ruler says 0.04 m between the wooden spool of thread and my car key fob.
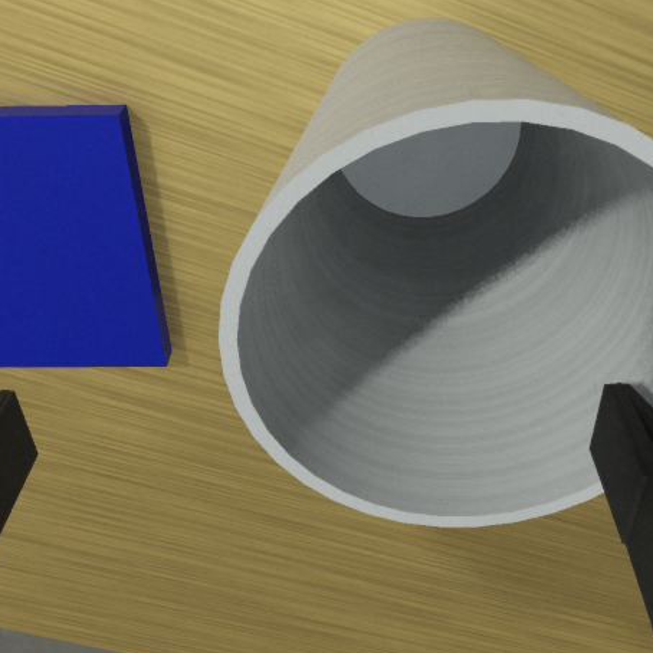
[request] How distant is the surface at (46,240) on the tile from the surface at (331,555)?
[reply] About 0.177 m apart.
